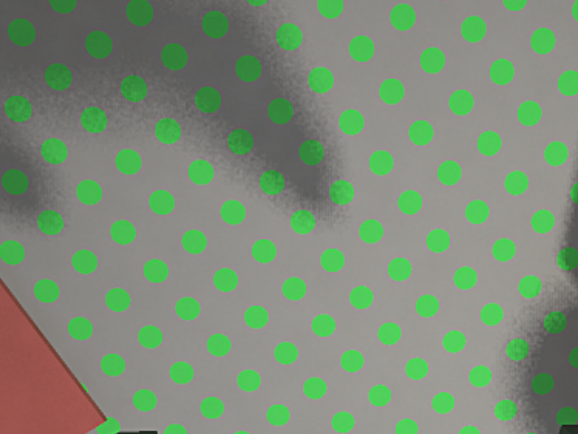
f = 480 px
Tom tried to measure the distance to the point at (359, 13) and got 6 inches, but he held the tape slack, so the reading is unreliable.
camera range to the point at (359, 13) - 6.8 inches
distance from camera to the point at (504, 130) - 6.7 inches
